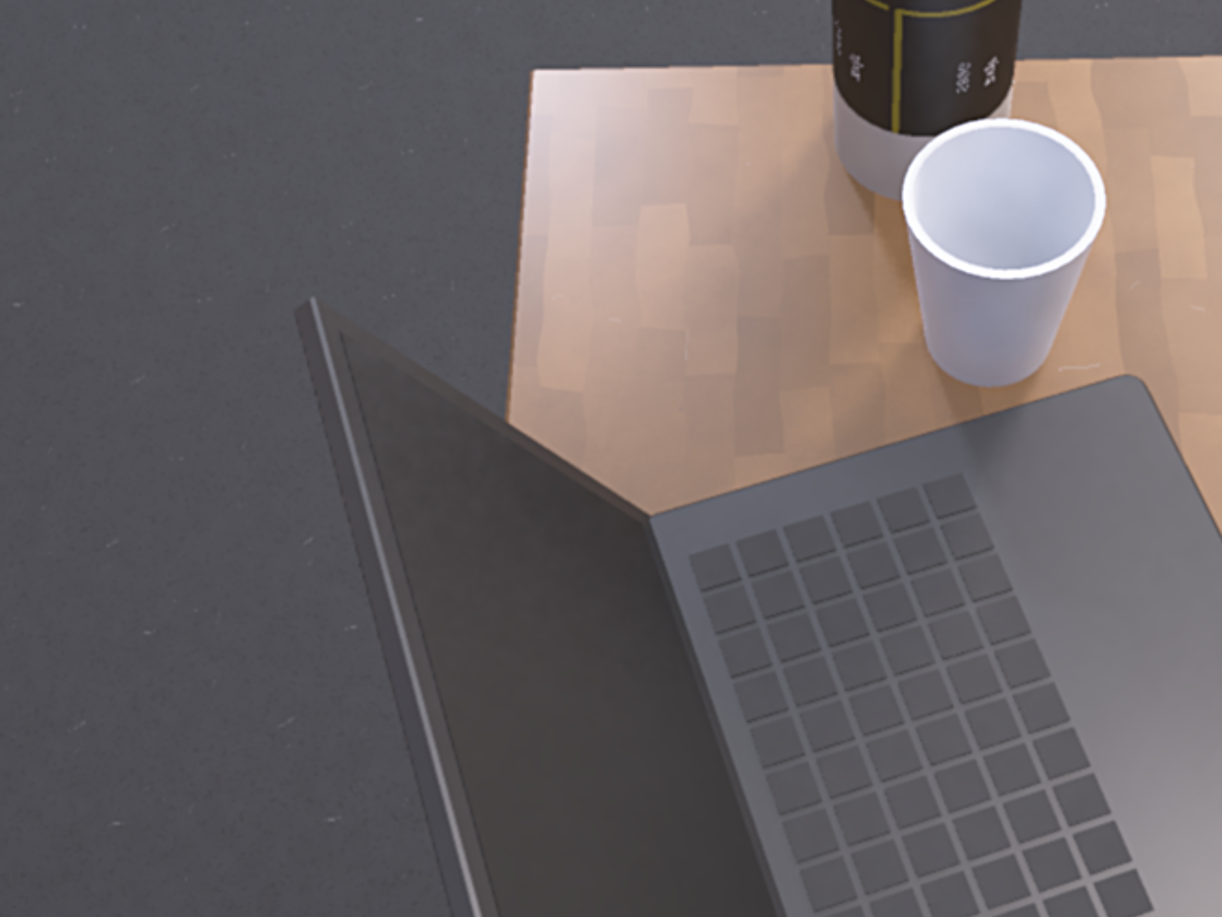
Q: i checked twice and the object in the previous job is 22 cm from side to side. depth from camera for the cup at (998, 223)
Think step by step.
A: Physical size ≈ 7.1 cm
Opposite edges: (905, 215), (1074, 282)
Size in pixels = sqrt((1074 - 905)^2 + (282 - 215)^2) = 182 px
Focal length ≈ 1770 px
Distance = focal length * physical size / size in pixels = 1770 * 7.1 / 182 = 69.0 cm
